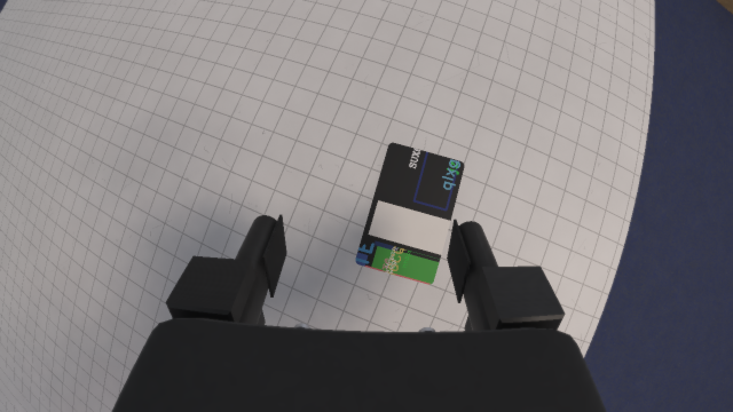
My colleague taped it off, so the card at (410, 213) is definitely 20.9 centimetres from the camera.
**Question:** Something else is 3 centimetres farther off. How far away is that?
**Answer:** 23.9 centimetres

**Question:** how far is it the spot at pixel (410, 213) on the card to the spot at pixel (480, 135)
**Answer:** 6.5 centimetres

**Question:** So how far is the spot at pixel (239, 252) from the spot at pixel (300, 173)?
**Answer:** 10.6 centimetres

